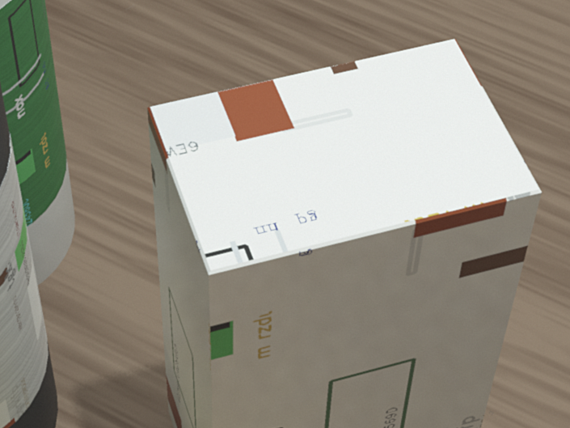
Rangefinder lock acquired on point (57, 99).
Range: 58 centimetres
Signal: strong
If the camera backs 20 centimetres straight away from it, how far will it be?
78 centimetres
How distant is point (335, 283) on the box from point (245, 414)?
7 centimetres
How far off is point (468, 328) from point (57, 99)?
20 centimetres
